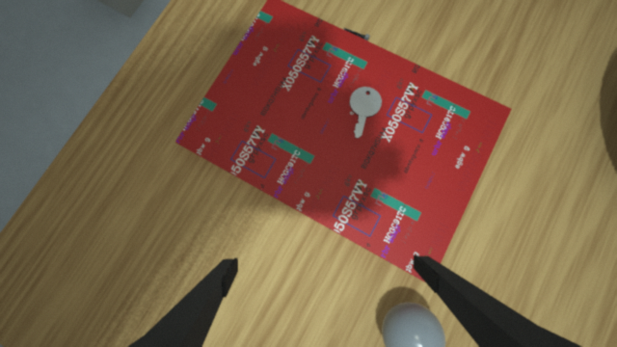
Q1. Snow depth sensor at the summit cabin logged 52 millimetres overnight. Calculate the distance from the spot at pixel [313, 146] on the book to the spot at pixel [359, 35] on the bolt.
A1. ~117 millimetres

